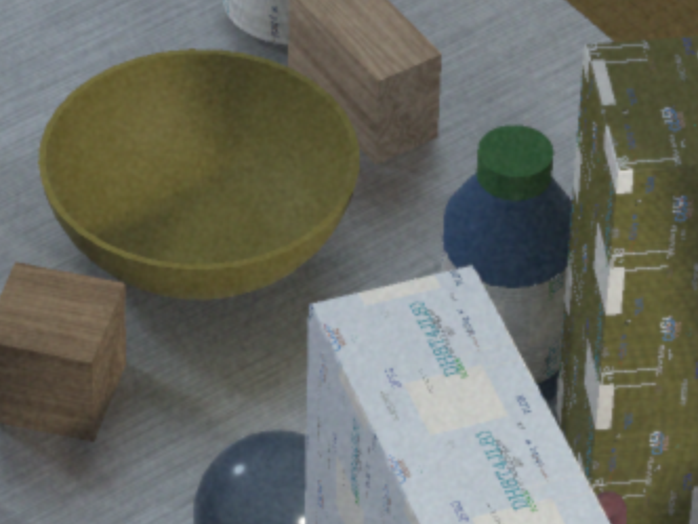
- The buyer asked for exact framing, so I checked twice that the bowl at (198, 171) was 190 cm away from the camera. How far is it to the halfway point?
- It works out to 95 cm.
